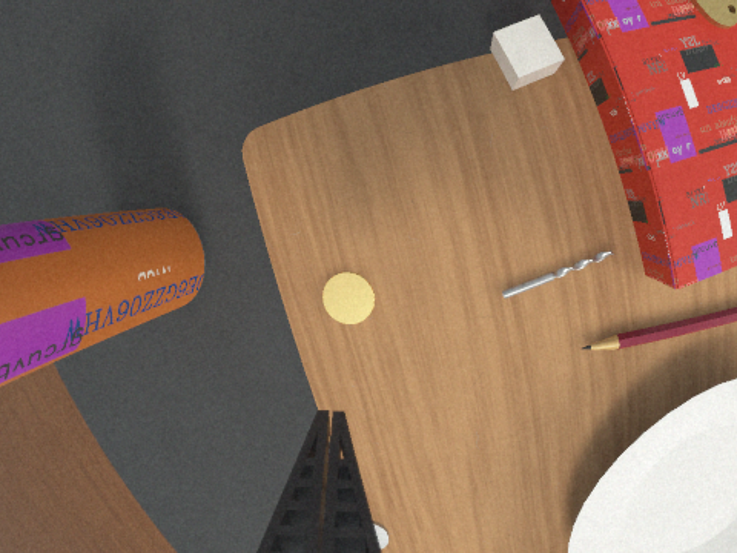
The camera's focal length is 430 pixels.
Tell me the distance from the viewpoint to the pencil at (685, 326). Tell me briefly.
The pencil at (685, 326) sits about 156mm away.
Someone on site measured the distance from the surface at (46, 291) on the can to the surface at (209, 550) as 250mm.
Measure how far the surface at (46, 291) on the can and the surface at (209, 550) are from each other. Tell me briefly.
It comes to 250mm.
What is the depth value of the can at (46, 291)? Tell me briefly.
Depth: 113mm.
